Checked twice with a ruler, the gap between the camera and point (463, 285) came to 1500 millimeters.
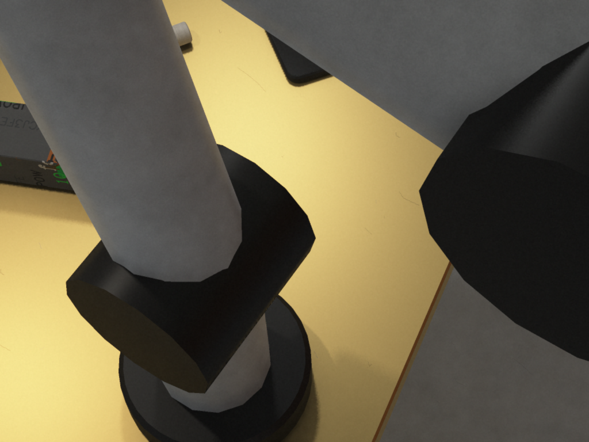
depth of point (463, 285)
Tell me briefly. The camera is 1500 millimeters from point (463, 285).
